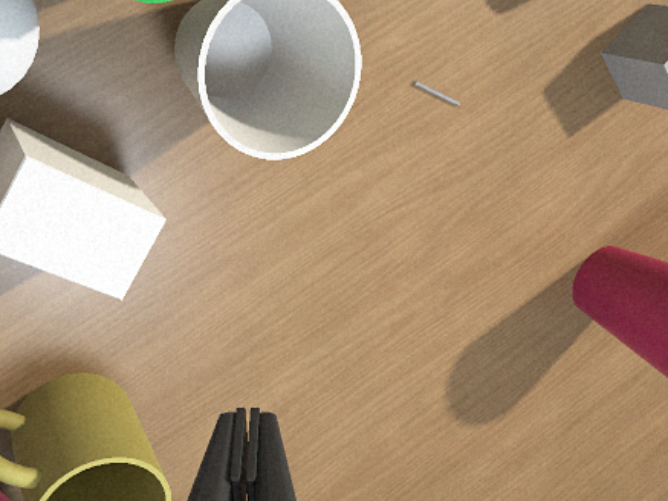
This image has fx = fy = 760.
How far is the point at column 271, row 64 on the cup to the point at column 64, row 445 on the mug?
~23 cm

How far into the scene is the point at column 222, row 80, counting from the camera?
~41 cm

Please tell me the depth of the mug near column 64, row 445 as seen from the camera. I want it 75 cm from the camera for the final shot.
~37 cm

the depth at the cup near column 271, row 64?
~41 cm

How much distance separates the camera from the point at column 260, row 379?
~50 cm

